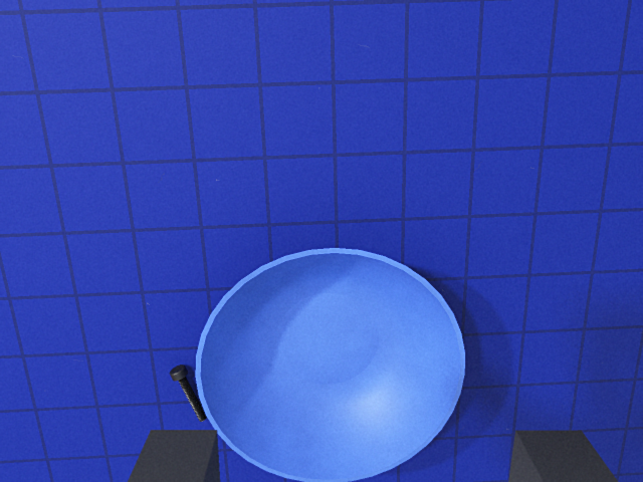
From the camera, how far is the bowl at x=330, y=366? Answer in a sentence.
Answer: The depth is 15 in.
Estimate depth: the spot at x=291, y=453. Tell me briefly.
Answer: 14.4 in from the camera.
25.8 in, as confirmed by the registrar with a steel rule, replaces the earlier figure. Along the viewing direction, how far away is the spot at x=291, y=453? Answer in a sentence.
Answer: The camera is 25.8 in from the spot at x=291, y=453.
